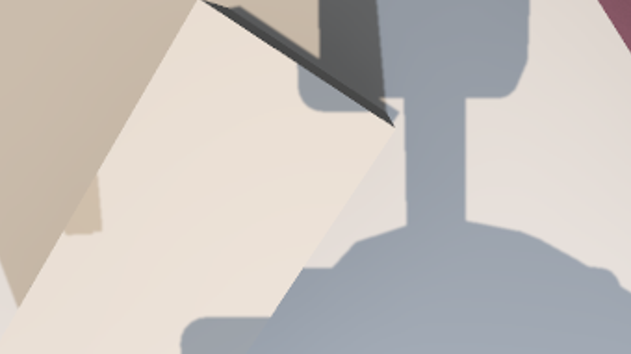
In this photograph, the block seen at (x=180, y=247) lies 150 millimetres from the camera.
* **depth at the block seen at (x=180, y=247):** 150 millimetres.
